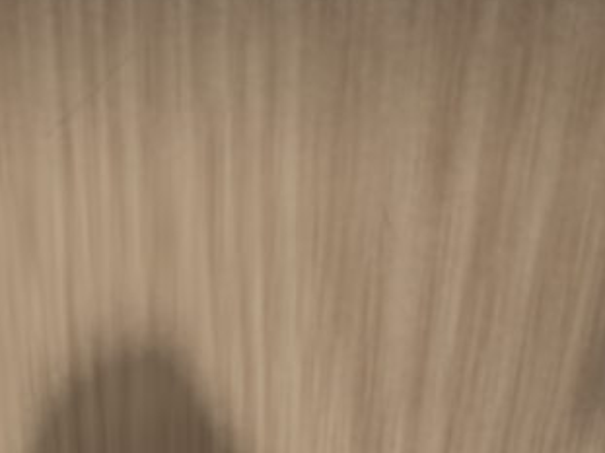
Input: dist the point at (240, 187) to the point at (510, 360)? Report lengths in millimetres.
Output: 53 mm
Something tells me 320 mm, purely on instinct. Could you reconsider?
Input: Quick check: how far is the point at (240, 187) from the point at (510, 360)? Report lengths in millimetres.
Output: 53 mm
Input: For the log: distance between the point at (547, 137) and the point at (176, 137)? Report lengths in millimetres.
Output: 55 mm
